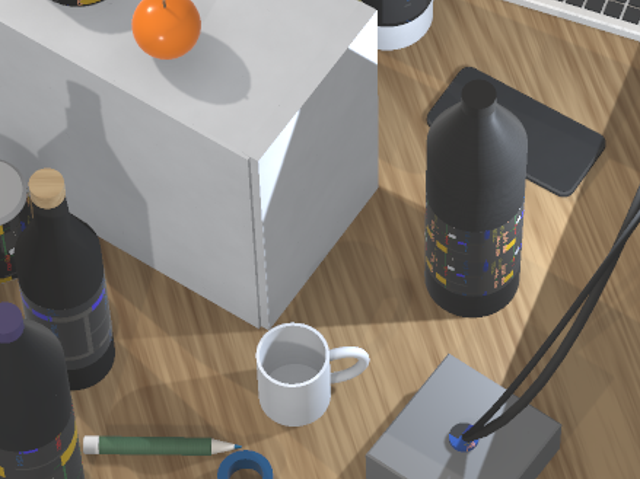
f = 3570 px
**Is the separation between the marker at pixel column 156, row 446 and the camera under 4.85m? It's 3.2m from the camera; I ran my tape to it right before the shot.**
Yes

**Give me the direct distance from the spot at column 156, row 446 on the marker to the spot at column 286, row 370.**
0.14m

